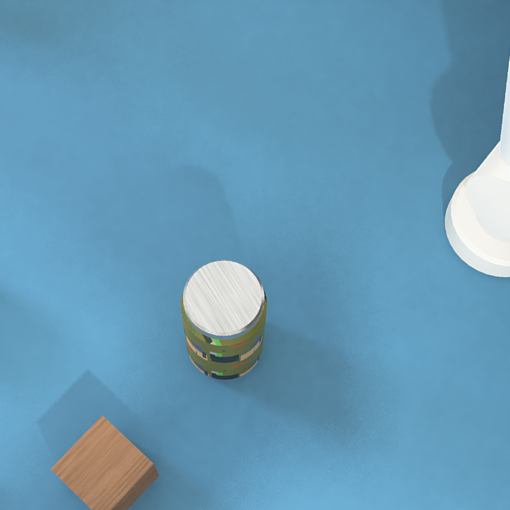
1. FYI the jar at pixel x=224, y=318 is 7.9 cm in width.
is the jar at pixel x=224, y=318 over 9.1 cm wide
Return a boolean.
false
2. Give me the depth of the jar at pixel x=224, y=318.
83 cm
